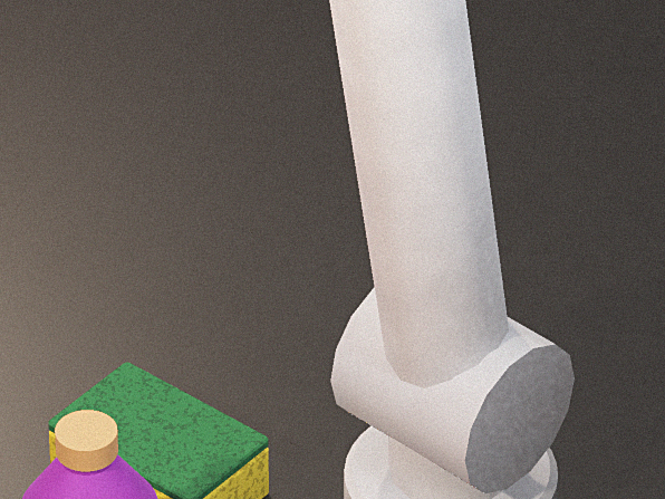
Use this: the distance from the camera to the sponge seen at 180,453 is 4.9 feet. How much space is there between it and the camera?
4.9 feet
